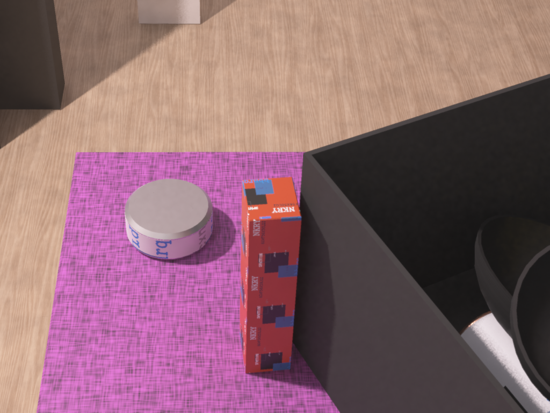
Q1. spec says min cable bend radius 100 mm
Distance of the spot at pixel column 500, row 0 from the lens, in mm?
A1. Around 2689 mm

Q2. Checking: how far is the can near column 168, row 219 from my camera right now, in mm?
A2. Around 964 mm

